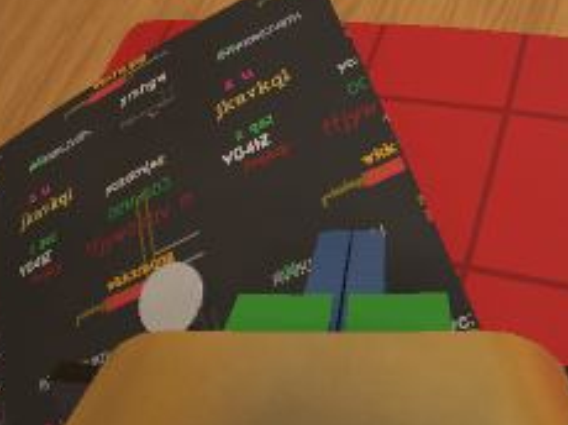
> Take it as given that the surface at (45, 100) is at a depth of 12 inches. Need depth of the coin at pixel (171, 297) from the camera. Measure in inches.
6.7 inches
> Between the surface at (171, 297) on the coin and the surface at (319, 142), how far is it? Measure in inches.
2.4 inches
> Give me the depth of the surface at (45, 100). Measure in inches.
12 inches
